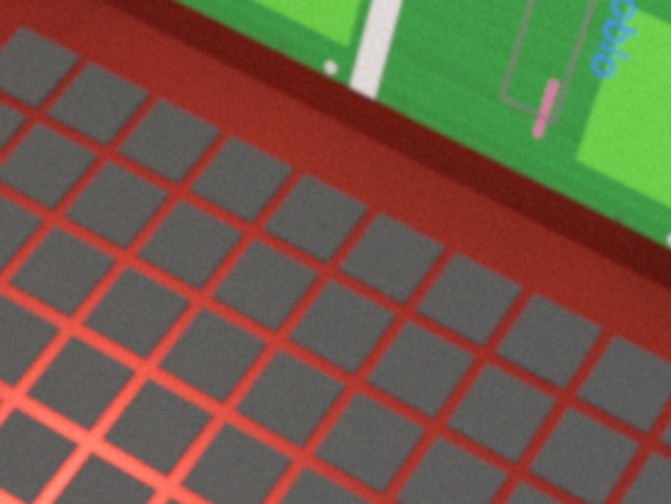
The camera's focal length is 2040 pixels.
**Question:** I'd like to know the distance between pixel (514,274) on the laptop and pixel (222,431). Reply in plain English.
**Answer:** Somewhere around 6.9 centimeters.

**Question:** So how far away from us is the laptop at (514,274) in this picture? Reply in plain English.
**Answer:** Approximately 42.3 centimeters.

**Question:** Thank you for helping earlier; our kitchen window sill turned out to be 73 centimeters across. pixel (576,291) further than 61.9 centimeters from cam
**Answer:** No.

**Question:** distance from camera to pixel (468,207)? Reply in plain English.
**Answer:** About 43.2 centimeters from the camera.

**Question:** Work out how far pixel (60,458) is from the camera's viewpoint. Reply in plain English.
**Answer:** It's roughly 40.7 centimeters from the lens.

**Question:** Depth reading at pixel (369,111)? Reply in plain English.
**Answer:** I'd estimate 44 centimeters.

